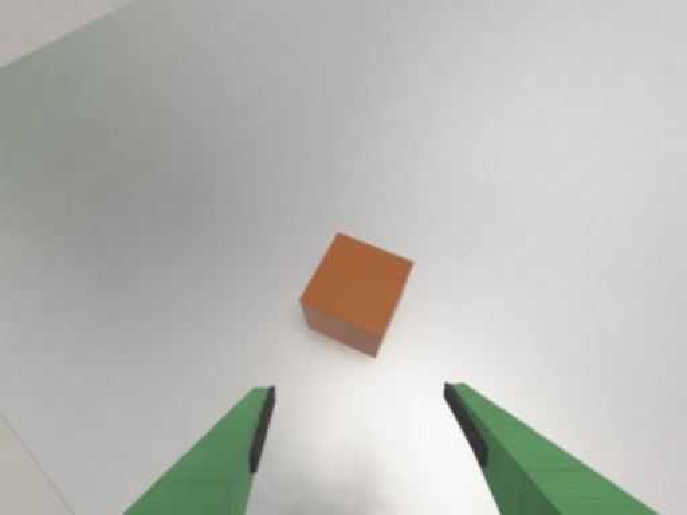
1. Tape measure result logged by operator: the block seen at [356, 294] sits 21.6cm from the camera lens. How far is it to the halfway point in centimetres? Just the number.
10.8
